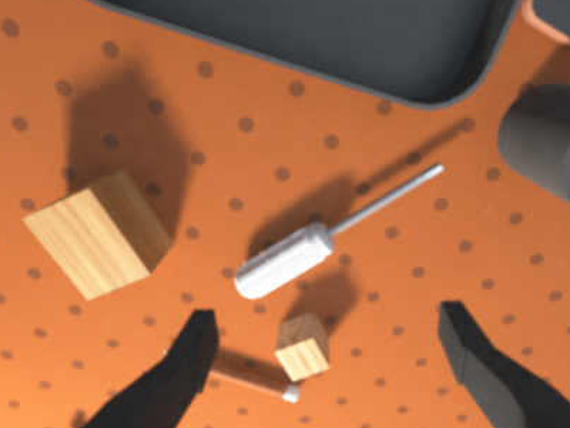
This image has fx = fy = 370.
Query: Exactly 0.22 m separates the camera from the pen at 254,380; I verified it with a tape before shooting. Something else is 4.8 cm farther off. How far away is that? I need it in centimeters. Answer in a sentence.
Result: It works out to 26.8 cm.
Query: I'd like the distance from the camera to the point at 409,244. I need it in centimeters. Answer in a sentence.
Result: The depth is 18.4 cm.
